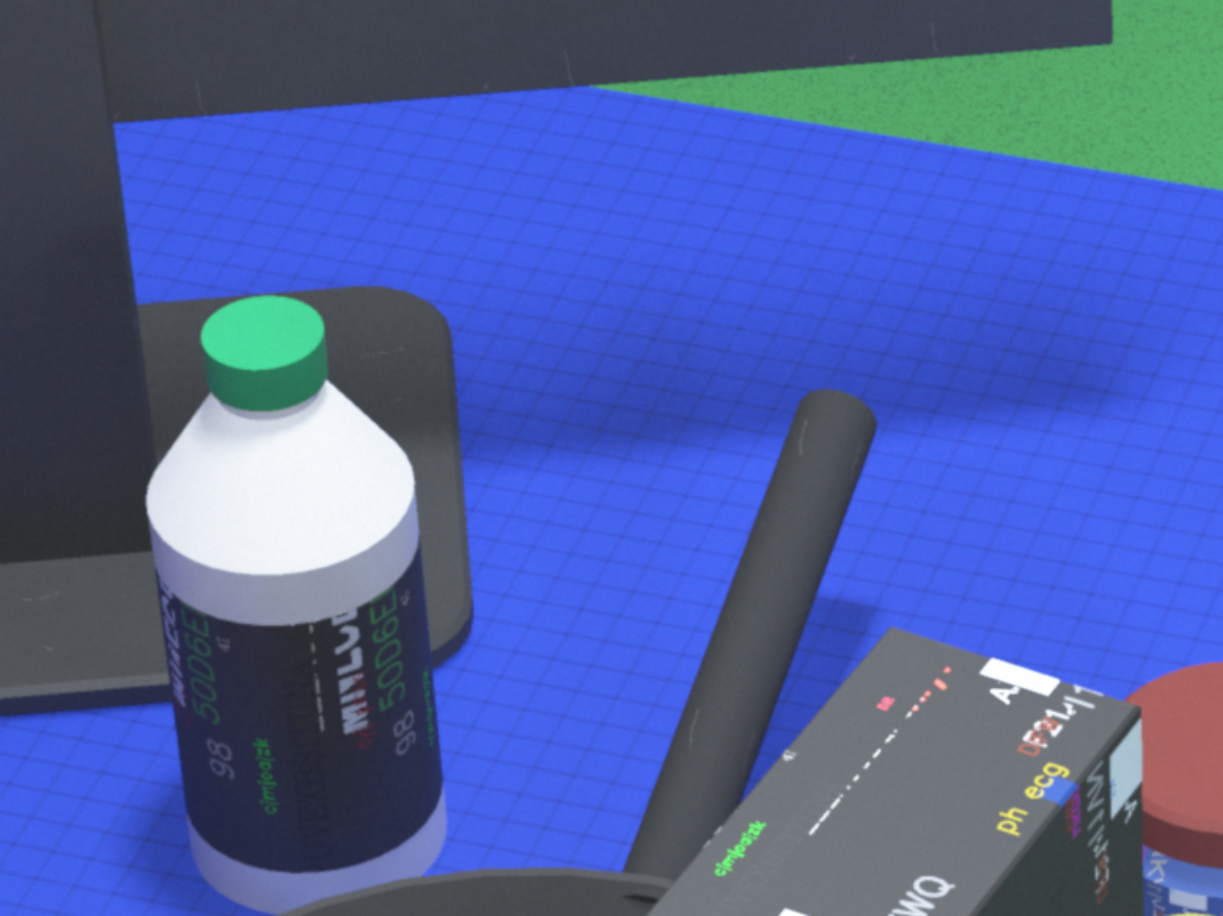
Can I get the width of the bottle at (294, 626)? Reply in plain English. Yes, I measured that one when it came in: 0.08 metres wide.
0.08 metres wide.

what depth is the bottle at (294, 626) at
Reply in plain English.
The camera is 2.09 metres from the bottle at (294, 626).

